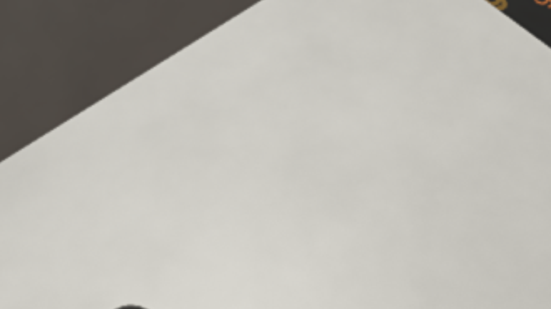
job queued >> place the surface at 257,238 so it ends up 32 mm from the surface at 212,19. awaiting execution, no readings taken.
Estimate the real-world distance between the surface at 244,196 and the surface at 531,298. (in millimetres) It comes to 146 mm.
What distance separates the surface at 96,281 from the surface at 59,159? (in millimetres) Somewhere around 72 mm.
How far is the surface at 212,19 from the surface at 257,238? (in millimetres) About 472 mm.
